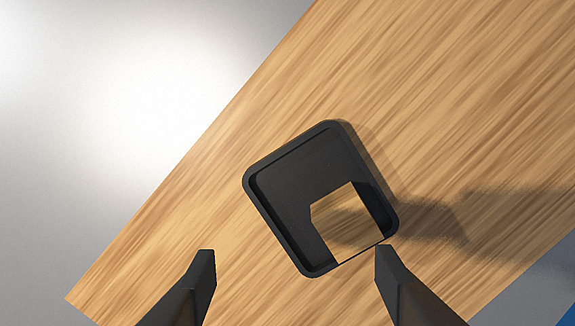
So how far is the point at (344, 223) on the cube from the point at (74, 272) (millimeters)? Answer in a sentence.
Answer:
The distance is about 244 millimetres.
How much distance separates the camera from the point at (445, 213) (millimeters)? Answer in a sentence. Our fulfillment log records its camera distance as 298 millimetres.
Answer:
It's 298 millimetres.
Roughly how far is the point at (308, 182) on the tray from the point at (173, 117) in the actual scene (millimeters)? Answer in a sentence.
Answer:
It comes to 121 millimetres.
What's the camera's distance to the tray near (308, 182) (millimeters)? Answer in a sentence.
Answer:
The camera is 294 millimetres from the tray near (308, 182).
